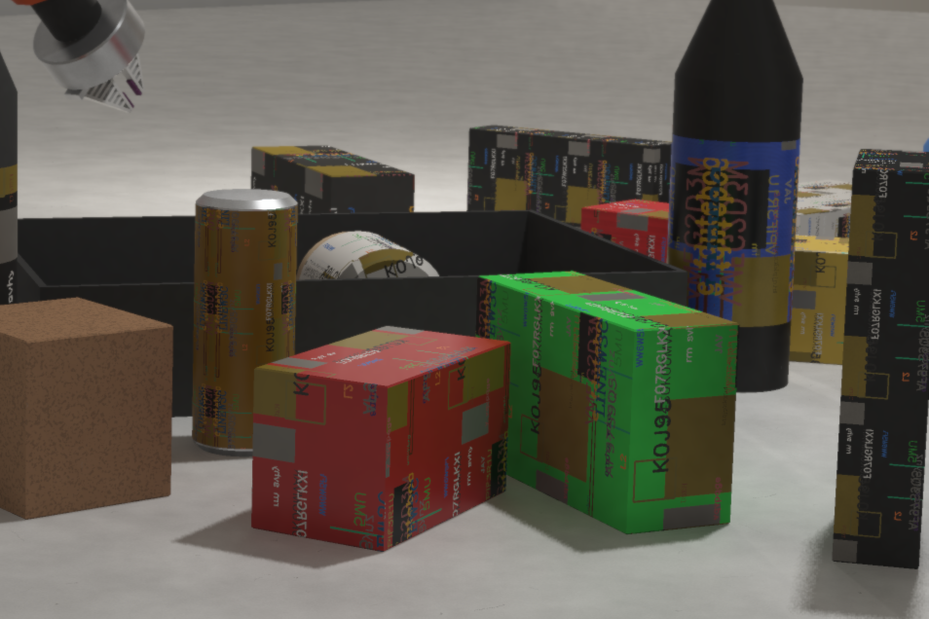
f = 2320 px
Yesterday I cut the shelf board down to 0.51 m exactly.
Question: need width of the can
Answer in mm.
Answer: About 52 mm.

